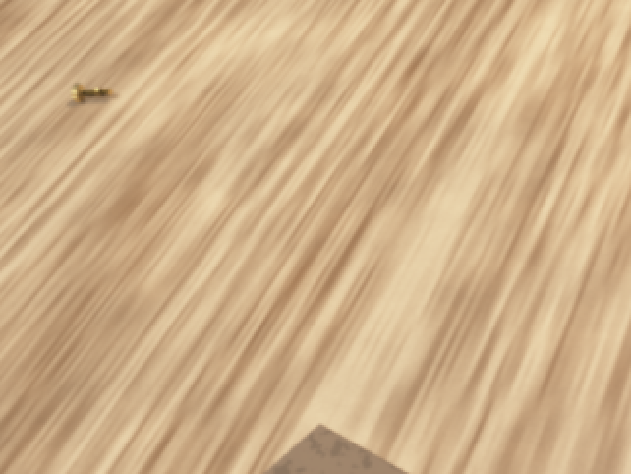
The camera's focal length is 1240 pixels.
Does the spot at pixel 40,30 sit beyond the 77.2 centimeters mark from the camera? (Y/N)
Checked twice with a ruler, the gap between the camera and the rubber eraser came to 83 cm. N.
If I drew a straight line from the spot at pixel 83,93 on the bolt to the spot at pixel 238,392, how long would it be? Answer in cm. 19.6 centimeters.
